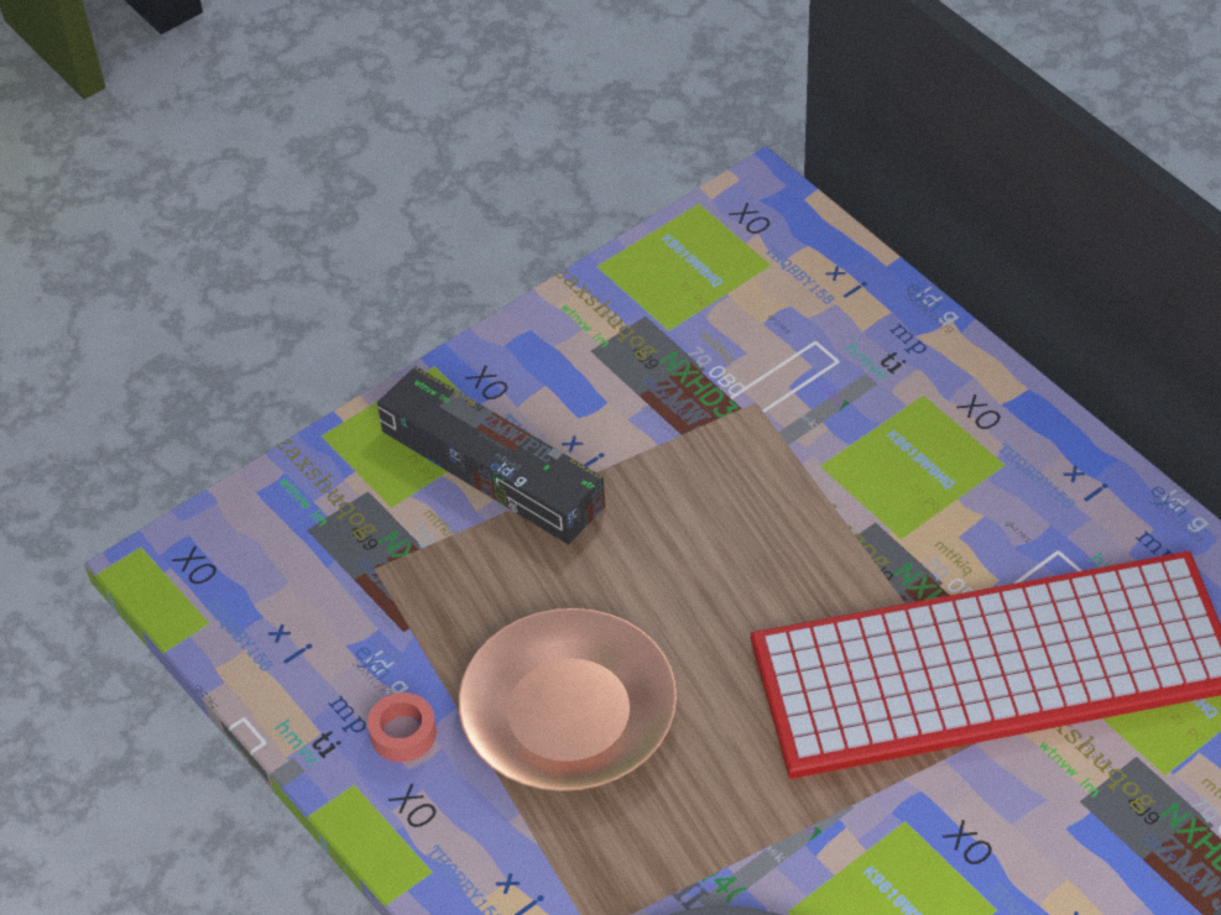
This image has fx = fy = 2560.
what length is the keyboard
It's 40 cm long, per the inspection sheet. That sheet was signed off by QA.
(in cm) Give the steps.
Actual size ≈ 40.0 cm (given)
So the length is 40.0 cm.
